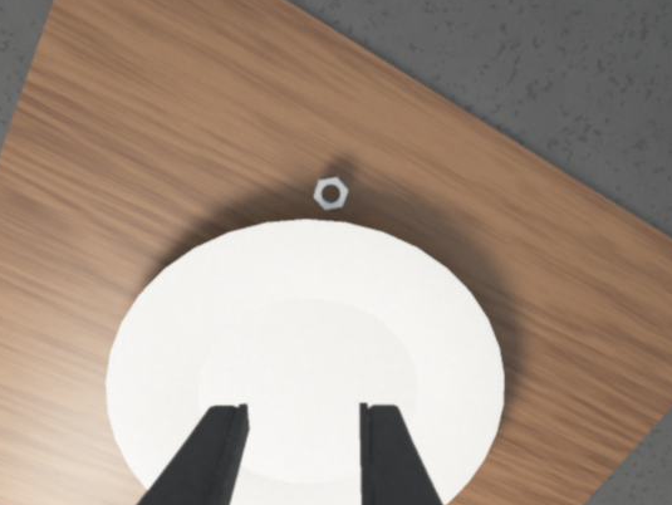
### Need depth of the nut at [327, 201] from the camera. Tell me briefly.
That's 0.302 m.

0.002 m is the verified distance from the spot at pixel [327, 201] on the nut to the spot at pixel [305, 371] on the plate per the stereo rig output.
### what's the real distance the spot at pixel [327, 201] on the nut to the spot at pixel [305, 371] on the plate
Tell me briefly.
0.002 m can't be right. It looks like about 0.108 m.

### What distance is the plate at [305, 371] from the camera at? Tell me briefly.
Close to 0.341 m.

